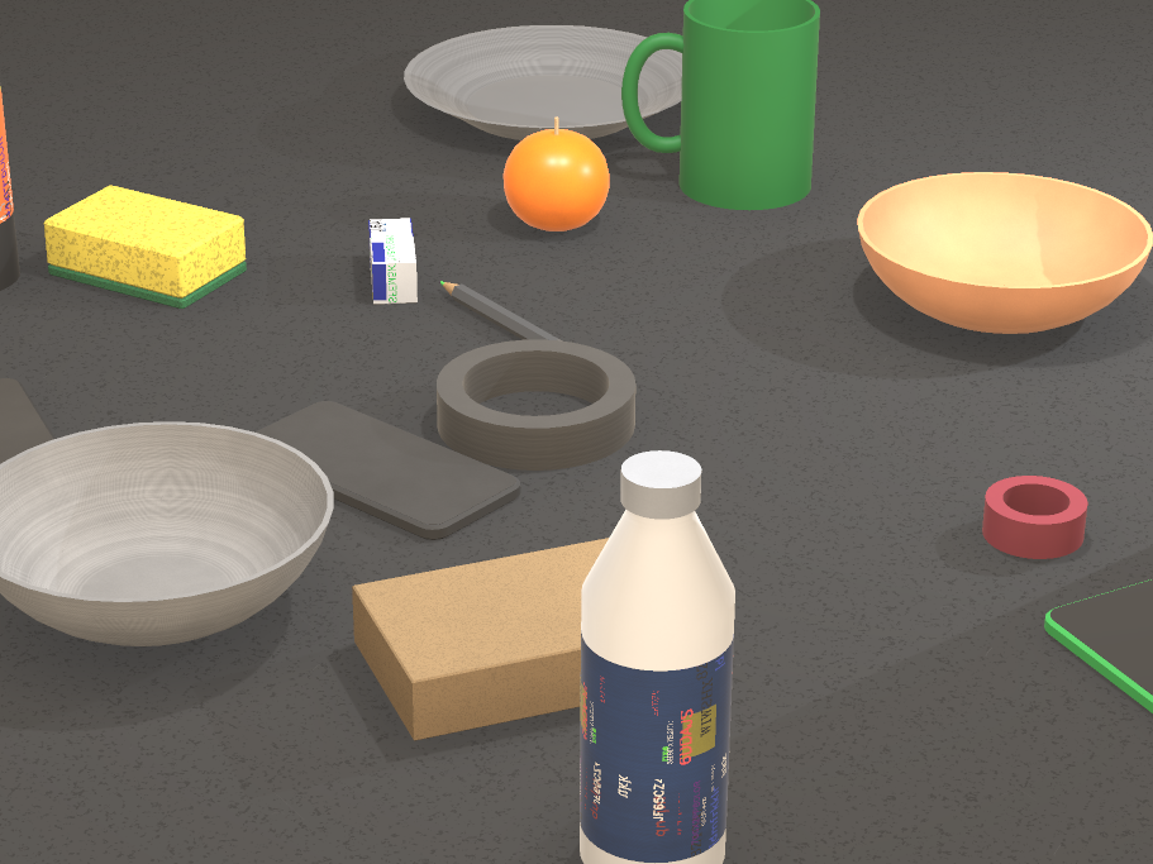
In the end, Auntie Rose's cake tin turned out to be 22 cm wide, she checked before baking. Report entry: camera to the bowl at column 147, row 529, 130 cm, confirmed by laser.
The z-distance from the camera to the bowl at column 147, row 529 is 130 cm.
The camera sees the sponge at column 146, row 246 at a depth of 153 cm.
